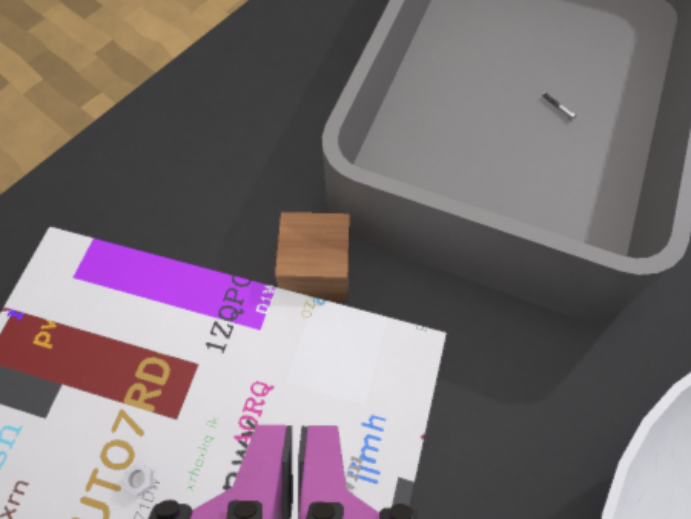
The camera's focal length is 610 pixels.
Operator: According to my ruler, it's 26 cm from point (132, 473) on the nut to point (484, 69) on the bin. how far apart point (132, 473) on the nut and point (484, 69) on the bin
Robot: 26 cm
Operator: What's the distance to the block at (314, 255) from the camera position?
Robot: 25.7 cm
